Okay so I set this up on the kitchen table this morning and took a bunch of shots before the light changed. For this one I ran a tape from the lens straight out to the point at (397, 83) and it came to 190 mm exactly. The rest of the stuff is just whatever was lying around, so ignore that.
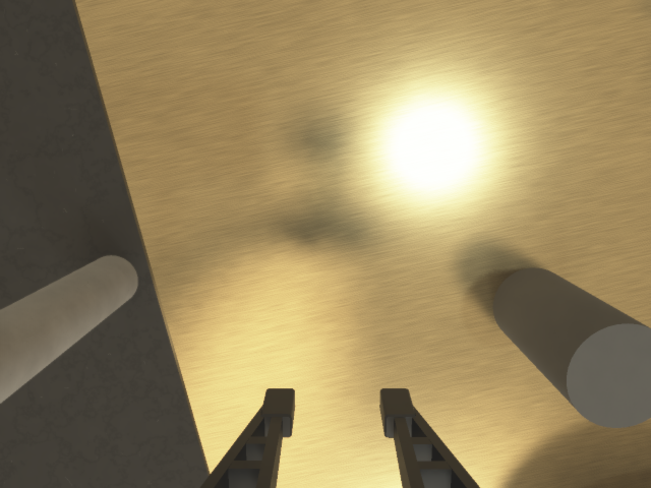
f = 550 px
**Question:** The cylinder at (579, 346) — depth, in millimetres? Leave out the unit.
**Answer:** 141

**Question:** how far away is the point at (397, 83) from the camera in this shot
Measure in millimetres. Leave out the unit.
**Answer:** 190

